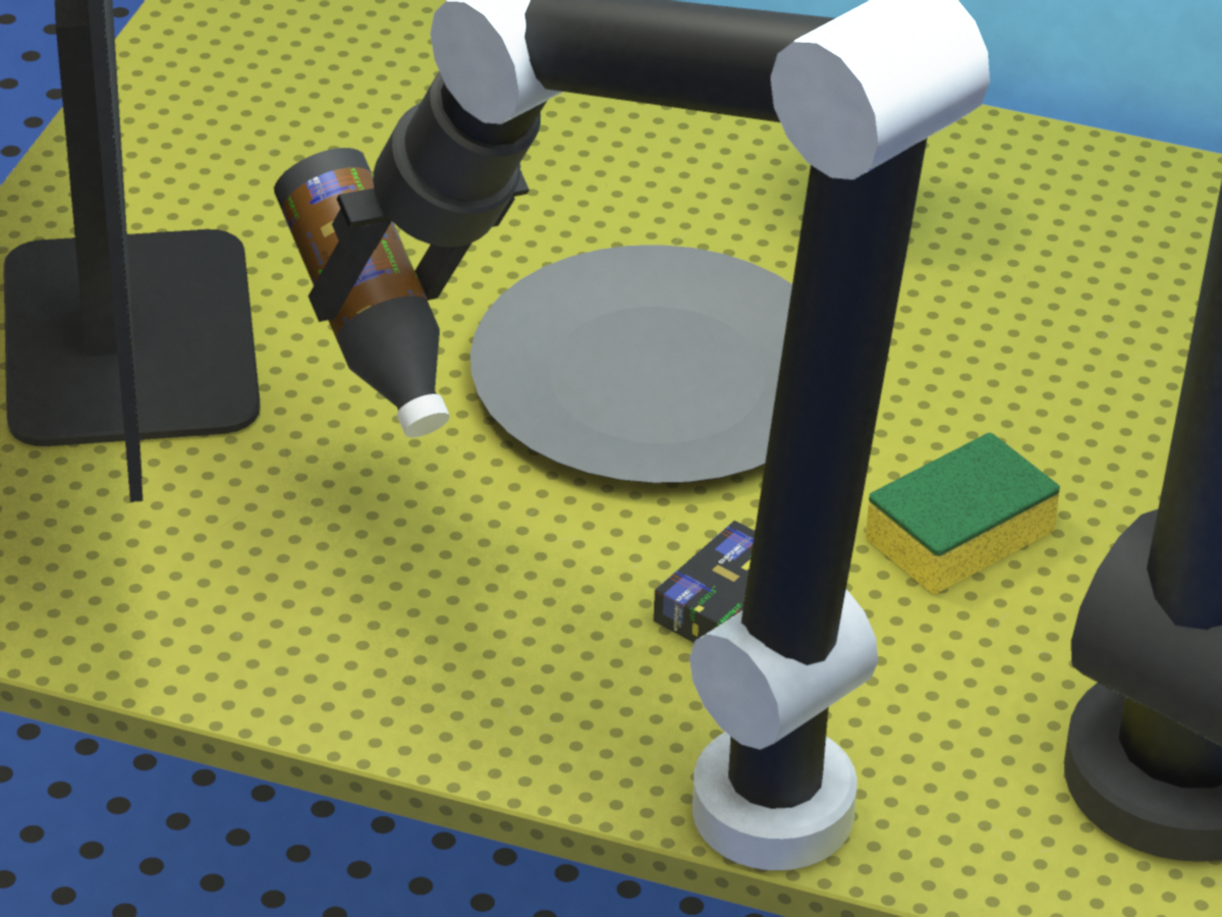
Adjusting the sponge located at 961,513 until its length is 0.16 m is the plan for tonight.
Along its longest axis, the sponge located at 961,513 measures 0.12 m.
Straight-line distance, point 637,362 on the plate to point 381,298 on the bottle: 0.31 m.
